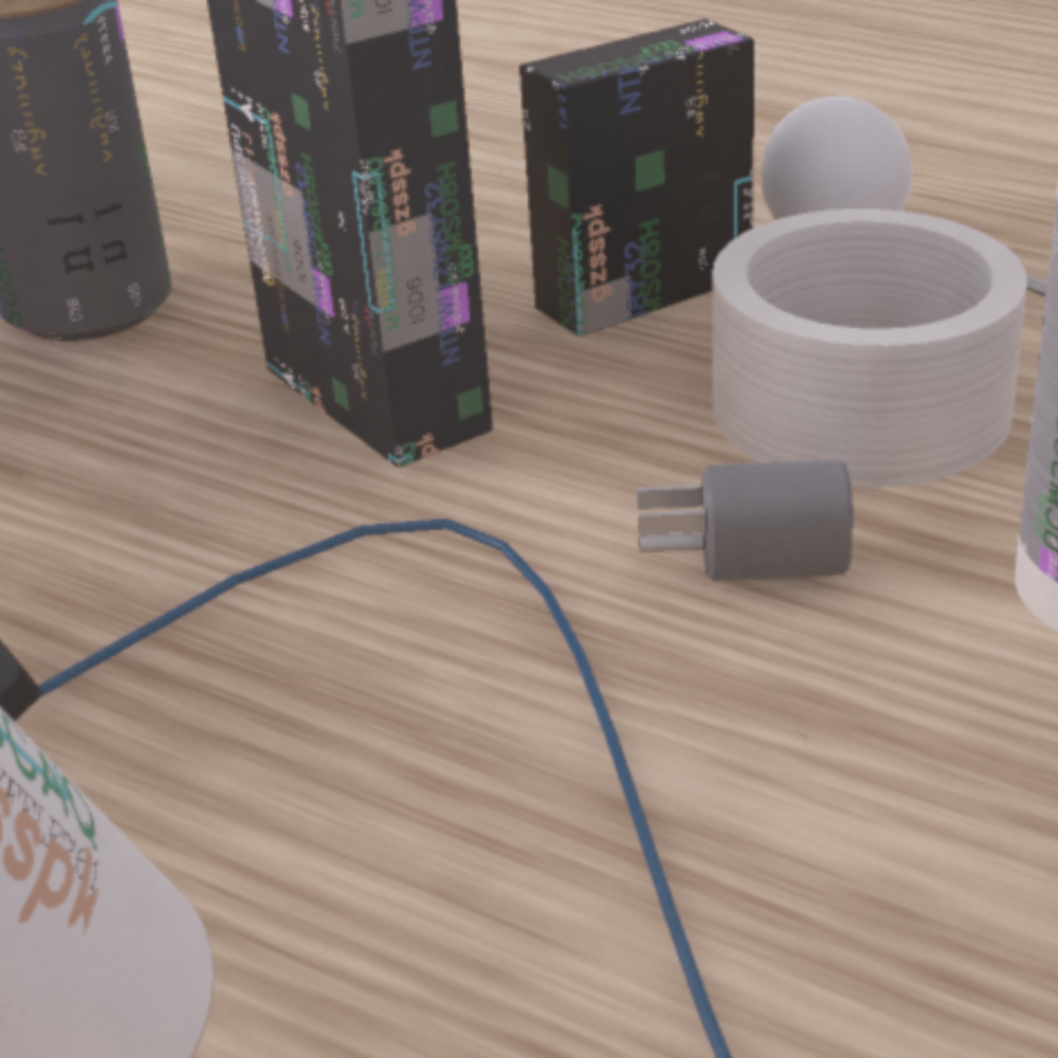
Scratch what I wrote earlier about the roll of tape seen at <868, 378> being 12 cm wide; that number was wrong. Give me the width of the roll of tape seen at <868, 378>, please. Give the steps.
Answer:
Distance ≈ 53.6 cm
Edges: (715, 348), (1018, 348)
Size in pixels = 1018 - 715 = 303 px
Focal length ≈ 1770 px
Real size = distance * size in pixels / focal length = 53.6 * 303 / 1770 = 9.2 cm
